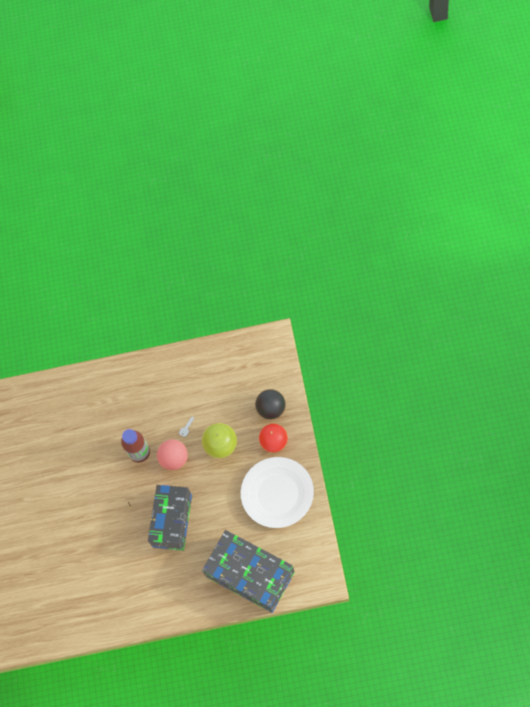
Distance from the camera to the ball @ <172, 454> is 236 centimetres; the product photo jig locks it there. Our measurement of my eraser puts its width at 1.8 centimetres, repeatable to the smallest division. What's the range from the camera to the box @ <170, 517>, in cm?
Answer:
It's 232 centimetres away.
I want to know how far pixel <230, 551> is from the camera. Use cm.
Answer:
Depth: 228 centimetres.
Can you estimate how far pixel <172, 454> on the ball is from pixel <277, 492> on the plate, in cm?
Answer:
It comes to 21 centimetres.
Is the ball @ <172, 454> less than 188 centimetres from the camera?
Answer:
No.
